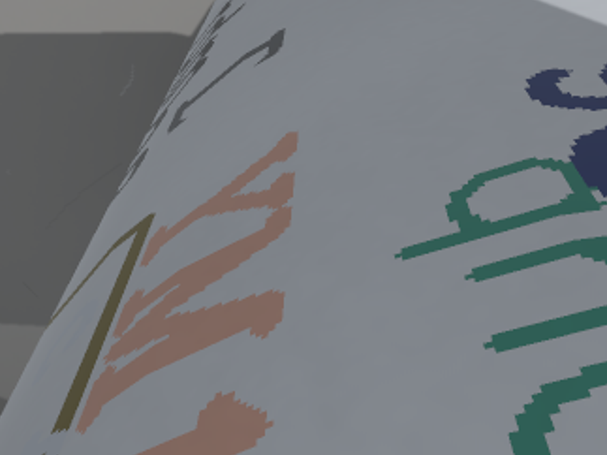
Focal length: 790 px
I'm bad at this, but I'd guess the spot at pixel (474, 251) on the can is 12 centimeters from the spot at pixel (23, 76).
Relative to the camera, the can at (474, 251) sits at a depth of 2 centimeters.
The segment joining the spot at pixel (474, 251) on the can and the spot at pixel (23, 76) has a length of 11 centimeters.
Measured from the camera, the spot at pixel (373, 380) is 2 centimeters away.
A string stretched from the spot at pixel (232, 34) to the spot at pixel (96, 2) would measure 6 centimeters.
